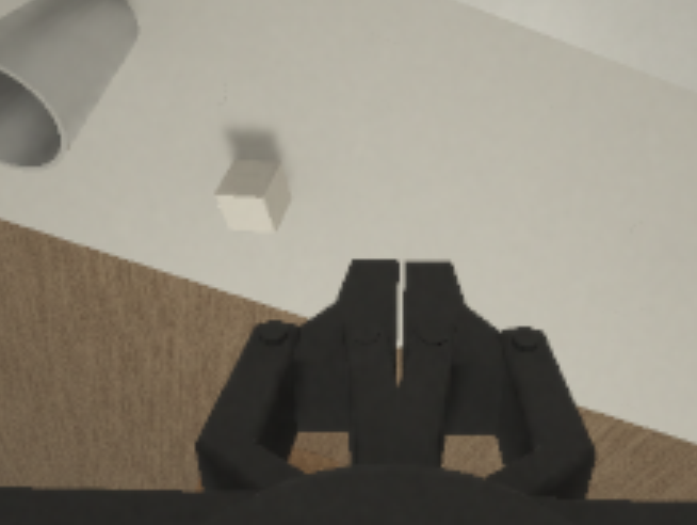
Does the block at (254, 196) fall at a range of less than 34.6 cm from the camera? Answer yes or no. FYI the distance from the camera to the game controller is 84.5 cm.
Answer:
no
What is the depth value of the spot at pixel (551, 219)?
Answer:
The z-distance from the camera to the spot at pixel (551, 219) is 43.3 cm.
